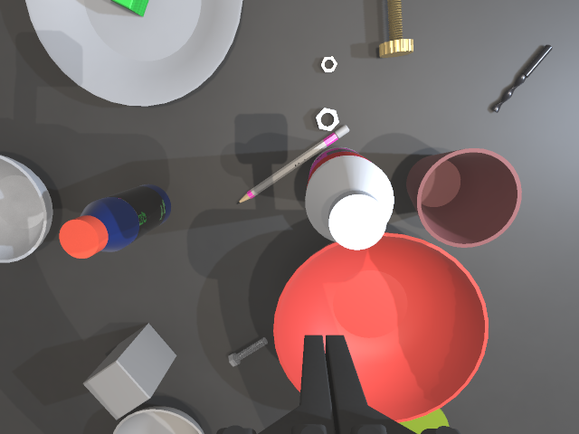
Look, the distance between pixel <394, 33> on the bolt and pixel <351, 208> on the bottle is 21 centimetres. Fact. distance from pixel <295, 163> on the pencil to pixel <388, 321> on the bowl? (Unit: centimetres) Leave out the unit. 19.4
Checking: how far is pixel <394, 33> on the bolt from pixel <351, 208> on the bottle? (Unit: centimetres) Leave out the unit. 21
